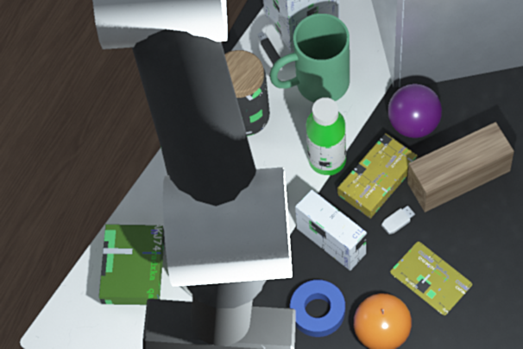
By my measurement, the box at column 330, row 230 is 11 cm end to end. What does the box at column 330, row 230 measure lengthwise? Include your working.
Real size = 11.0 cm (as stated)
So the length is 11.0 cm.
